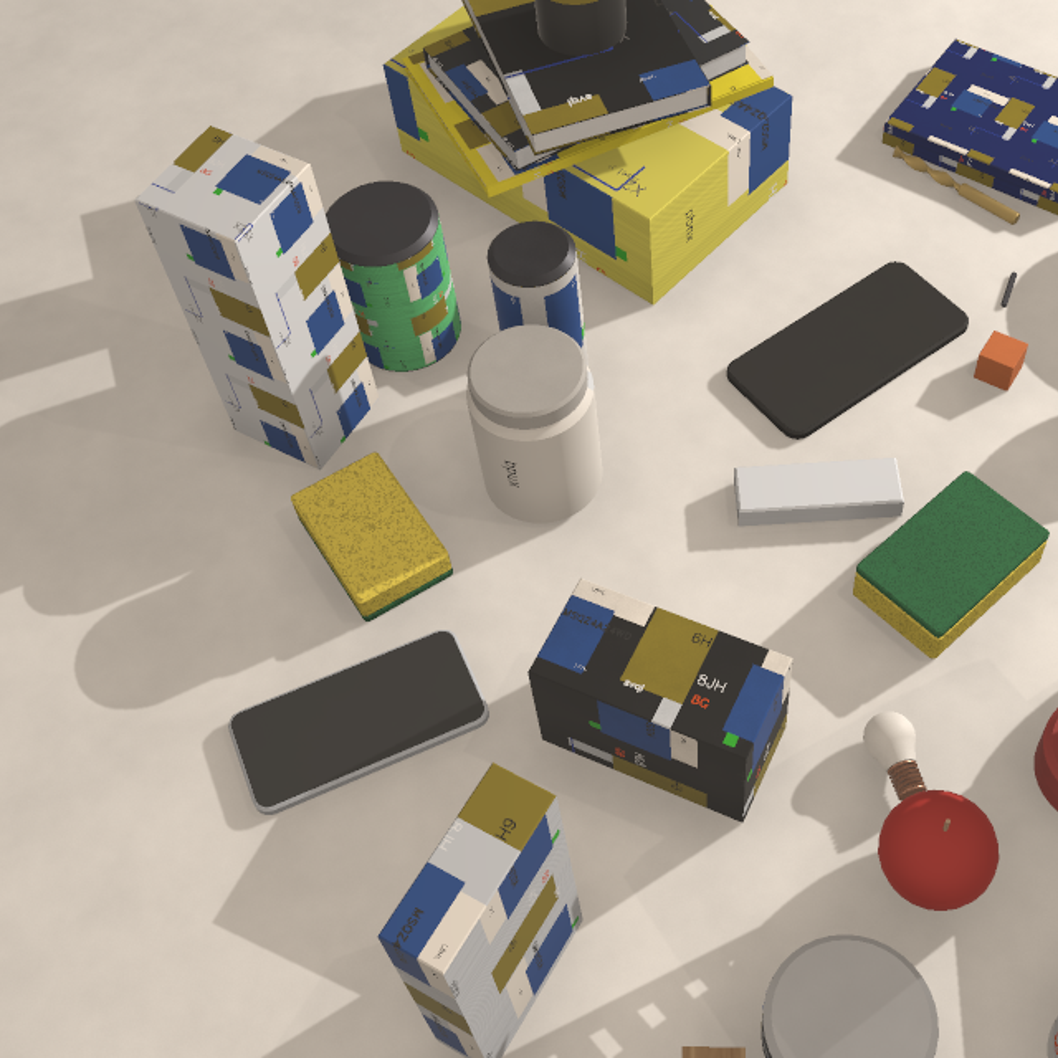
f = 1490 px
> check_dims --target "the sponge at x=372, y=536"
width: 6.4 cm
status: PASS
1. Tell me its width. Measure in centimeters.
6.4
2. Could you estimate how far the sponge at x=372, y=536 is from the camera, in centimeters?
90.2
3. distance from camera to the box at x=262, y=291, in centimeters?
82.7
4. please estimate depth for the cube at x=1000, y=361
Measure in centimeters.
95.4
